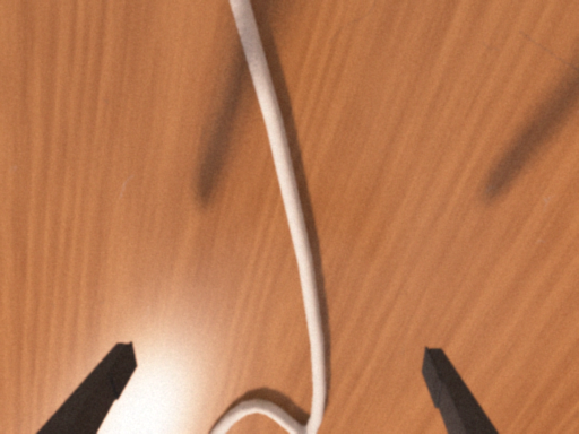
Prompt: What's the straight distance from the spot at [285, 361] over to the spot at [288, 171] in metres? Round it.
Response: Roughly 0.1 m.

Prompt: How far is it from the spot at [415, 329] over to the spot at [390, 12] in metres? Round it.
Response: Looks like 0.13 m.

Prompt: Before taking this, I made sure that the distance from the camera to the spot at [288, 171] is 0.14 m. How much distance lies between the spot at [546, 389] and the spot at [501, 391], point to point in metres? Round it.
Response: Straight line: 0.02 m.

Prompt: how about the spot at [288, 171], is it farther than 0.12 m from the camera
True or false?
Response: True

